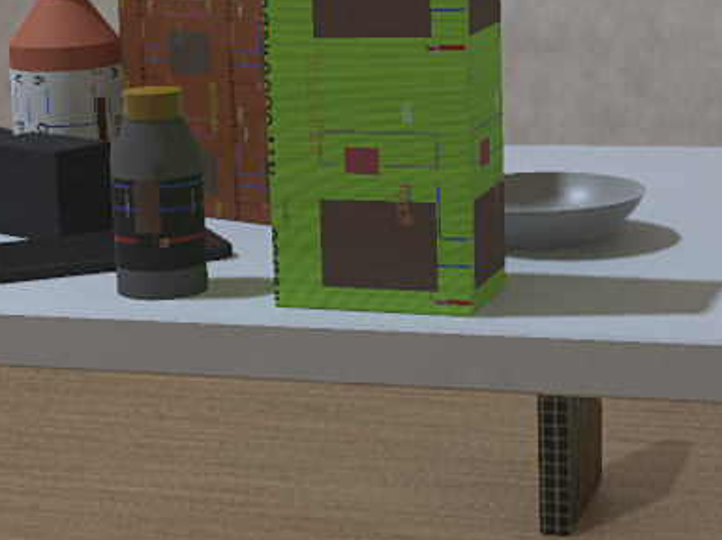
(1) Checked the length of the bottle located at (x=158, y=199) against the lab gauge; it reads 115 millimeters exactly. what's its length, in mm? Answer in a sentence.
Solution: The answer is 115 millimeters.
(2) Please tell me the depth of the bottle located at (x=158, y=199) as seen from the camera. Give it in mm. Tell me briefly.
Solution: Depth: 1199 millimeters.
